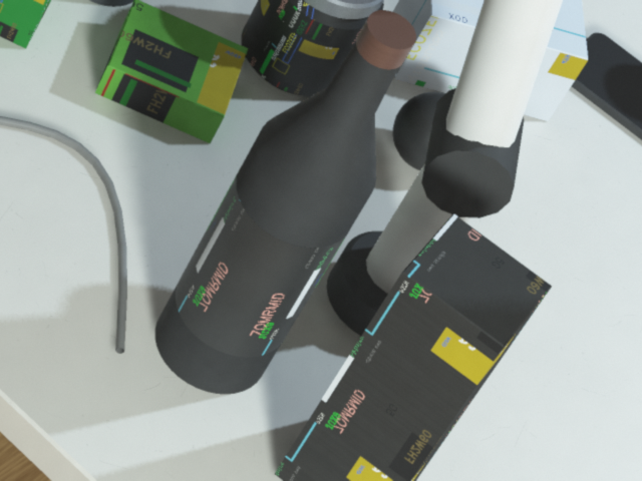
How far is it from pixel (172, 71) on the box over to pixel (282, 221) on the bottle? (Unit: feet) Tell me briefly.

Somewhere around 0.9 ft.

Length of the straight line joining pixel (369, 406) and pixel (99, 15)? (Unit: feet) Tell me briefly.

1.4 ft

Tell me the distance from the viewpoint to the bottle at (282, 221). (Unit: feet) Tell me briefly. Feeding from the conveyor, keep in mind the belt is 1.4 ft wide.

Around 5.3 ft.

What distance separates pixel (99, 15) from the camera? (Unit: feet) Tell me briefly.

Roughly 6.3 ft from the viewpoint.

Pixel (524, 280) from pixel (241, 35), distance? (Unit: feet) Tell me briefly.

About 1.4 ft.

